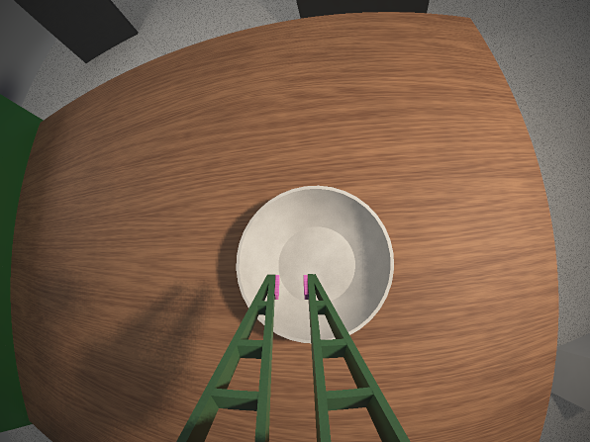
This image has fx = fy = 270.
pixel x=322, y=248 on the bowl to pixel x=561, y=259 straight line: 1457mm
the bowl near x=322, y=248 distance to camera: 262mm
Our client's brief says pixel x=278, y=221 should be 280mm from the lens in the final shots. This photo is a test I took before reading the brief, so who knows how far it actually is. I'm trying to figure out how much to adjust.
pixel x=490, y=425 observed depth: 185mm
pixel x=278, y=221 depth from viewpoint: 262mm
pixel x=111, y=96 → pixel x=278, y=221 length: 434mm
